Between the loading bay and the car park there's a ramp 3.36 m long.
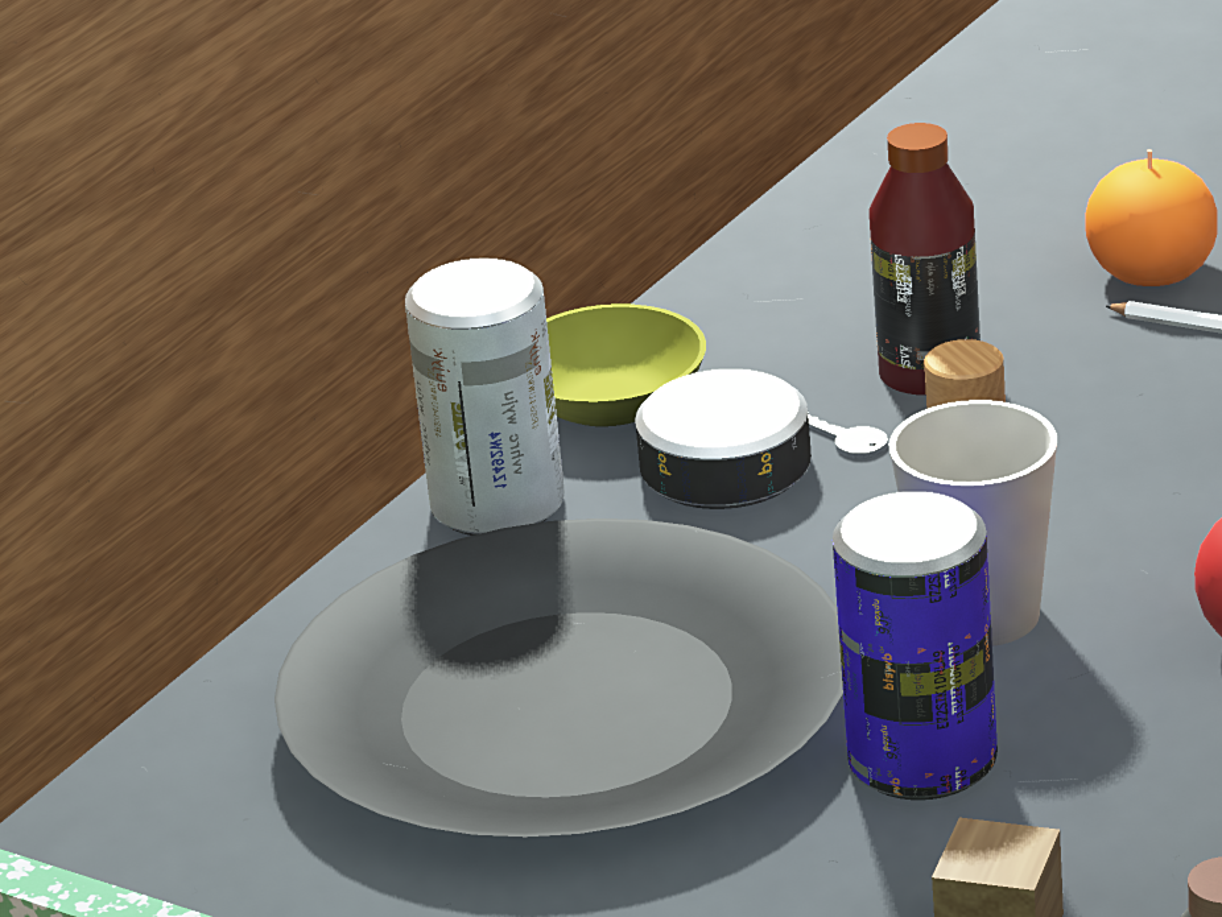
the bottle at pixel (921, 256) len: 0.12 m
